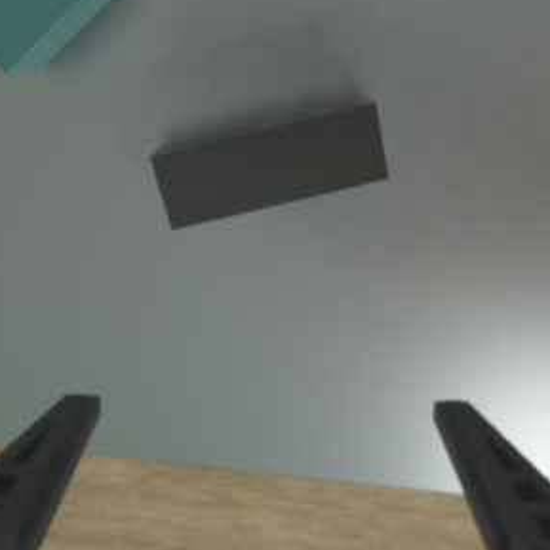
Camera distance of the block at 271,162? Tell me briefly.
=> Along the camera's viewing axis, the block at 271,162 is 30.9 cm out.
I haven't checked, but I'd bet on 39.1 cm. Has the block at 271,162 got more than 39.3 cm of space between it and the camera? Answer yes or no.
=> No
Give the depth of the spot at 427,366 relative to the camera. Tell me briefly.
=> The spot at 427,366 has a depth from the camera of 37.1 cm.
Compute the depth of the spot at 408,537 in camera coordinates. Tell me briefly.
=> The camera sees the spot at 408,537 at a depth of 147.4 cm.
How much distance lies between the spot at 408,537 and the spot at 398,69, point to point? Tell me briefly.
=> The distance from the spot at 408,537 to the spot at 398,69 is 132.1 cm.
